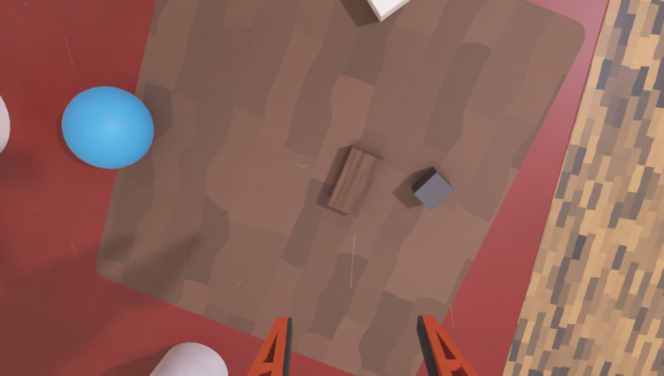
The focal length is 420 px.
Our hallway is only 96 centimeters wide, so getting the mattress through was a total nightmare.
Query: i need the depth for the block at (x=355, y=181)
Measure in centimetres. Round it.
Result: Approx. 36 centimeters.
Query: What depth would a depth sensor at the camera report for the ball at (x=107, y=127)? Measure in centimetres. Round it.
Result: Approx. 33 centimeters.
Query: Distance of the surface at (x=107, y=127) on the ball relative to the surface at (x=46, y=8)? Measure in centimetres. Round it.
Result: Approx. 15 centimeters.
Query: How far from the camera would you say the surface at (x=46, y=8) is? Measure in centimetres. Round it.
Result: Approx. 37 centimeters.
